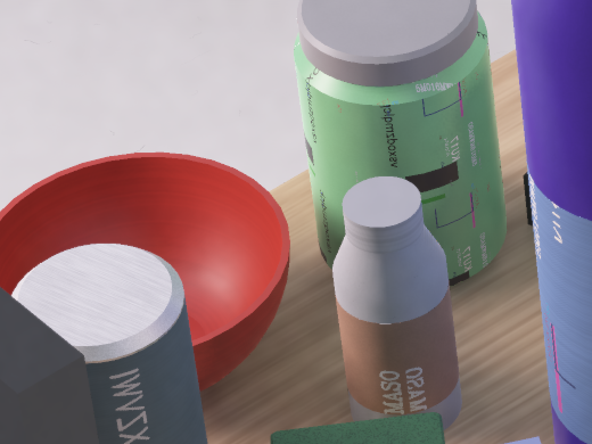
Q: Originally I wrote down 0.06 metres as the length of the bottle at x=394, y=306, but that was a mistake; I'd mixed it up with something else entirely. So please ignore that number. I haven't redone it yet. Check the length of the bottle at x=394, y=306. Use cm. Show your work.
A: Depth ~ 220.8 cm
Endpoints: (378, 176), (407, 415)
Span in the image = sqrt((407 - 378)**2 + (415 - 176)**2) = 241 px
Focal length ~ 5760 px
Real span = depth * span in the image / focal length = 220.8 * 241 / 5760 = 9.2 cm
